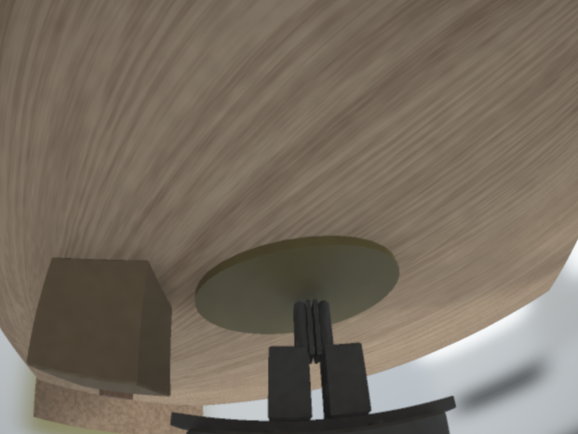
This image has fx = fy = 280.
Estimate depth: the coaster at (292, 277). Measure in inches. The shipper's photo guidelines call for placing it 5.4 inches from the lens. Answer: 4.3 inches.
